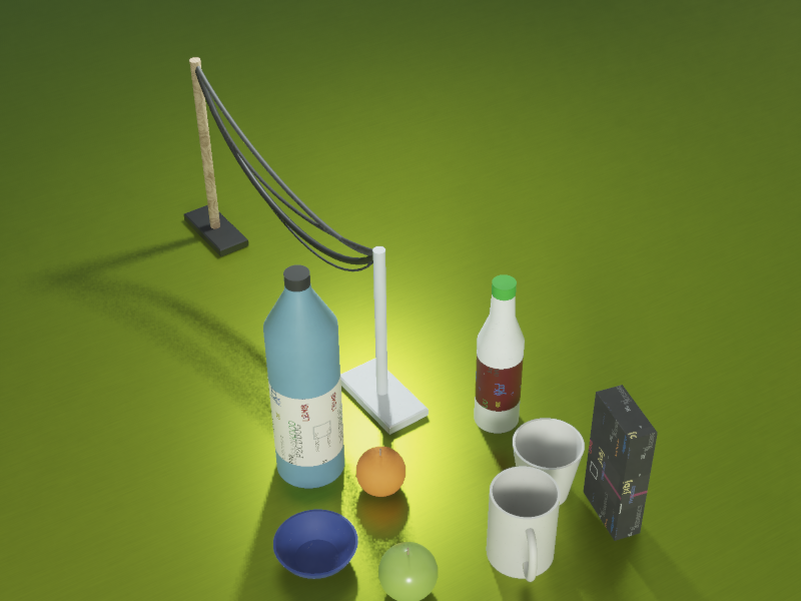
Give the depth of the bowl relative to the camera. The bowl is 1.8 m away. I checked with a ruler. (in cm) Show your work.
Distance ≈ 180.0 cm (as stated)
No estimate is needed, so the answer is 180.0 cm.
